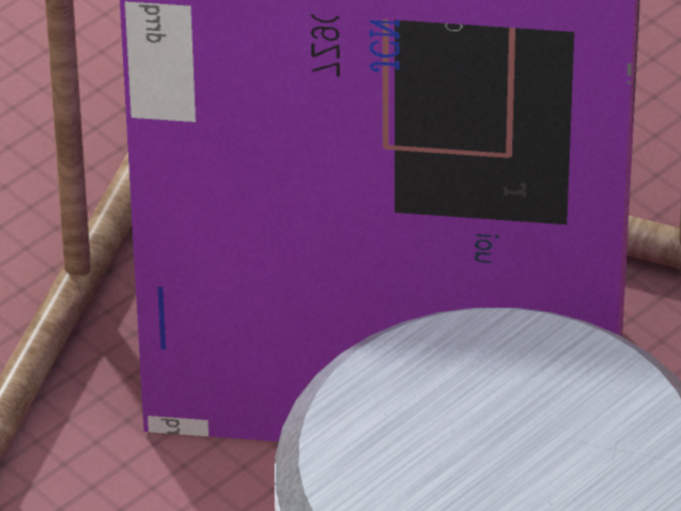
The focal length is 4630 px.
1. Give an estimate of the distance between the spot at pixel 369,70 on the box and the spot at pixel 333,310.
64 mm
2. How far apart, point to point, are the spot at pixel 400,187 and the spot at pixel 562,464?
110 mm
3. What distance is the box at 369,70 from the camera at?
837 mm
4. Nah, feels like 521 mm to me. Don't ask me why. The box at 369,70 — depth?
837 mm
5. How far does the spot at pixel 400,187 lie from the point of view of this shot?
858 mm
